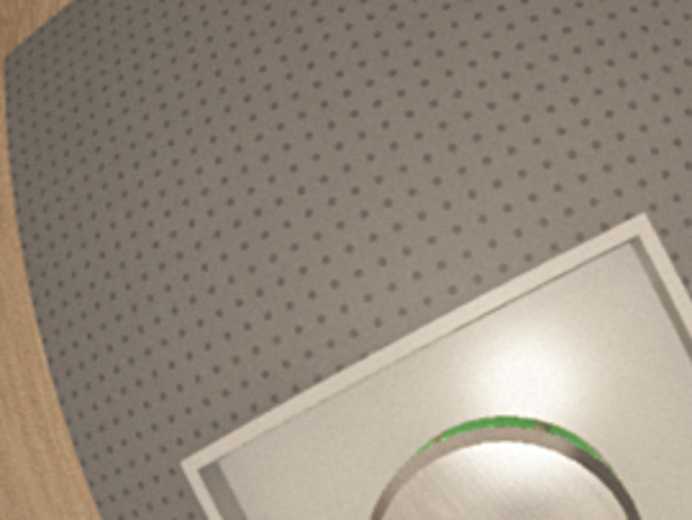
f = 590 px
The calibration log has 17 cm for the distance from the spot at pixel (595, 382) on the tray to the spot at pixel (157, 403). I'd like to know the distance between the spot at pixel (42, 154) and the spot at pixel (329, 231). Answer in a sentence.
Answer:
The 3D distance between the spot at pixel (42, 154) and the spot at pixel (329, 231) comes to 16 cm.
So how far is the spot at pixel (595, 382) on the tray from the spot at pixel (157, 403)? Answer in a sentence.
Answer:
In the real scene, the spot at pixel (595, 382) on the tray and the spot at pixel (157, 403) are separated by 17 cm, point to point.
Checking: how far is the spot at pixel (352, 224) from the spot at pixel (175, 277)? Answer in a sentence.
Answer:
In the real scene, the spot at pixel (352, 224) and the spot at pixel (175, 277) are separated by 8 cm, point to point.
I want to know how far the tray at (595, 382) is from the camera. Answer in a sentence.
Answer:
Seen from the camera, the tray at (595, 382) lies at a depth of 18 cm.
